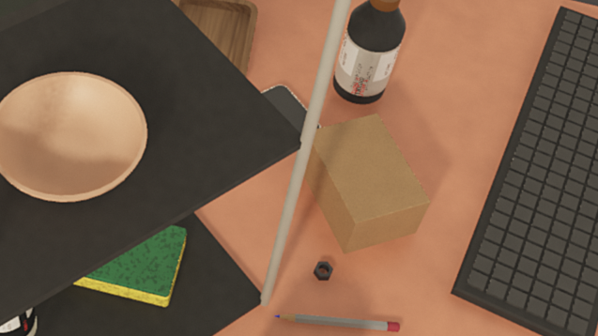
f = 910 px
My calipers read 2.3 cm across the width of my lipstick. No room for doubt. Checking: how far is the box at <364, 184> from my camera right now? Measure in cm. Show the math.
True span ≈ 9.6 cm
Opposite edges: (318, 205), (405, 160)
Apparent span = √((405 - 318)² + (205 - 160)²) = 98 px
Depth = focal length × true span / apparent span = 910 × 9.6 / 98 = 89.1 cm
